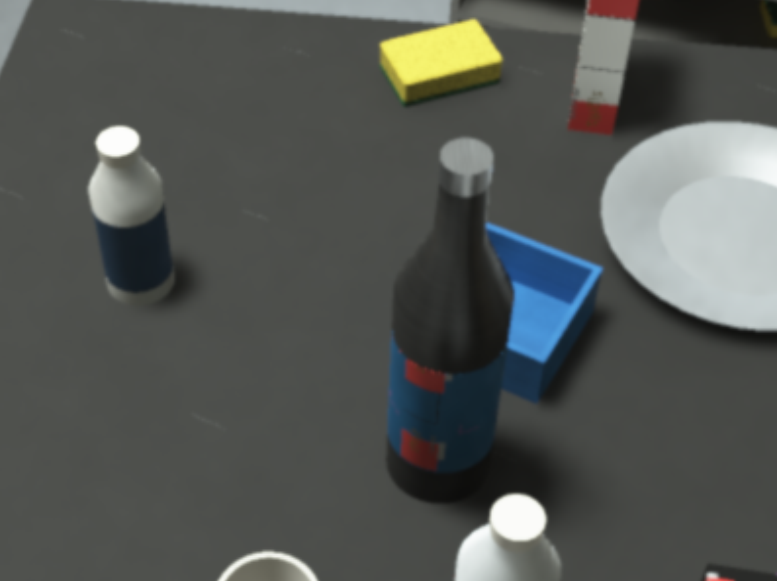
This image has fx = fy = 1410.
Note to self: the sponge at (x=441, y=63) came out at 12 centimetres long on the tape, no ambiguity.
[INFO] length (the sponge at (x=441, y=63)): 12 centimetres
